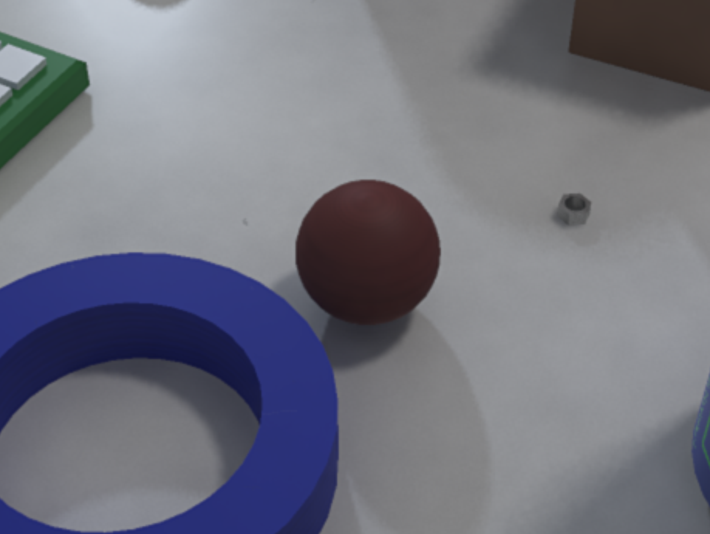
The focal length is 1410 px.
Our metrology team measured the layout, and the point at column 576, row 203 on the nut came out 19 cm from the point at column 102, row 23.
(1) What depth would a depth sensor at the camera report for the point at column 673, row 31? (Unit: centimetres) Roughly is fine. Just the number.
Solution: 48
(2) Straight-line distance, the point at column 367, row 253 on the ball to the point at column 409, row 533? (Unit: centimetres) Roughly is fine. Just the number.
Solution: 8
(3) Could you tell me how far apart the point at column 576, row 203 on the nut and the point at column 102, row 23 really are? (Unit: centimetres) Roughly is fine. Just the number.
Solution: 19
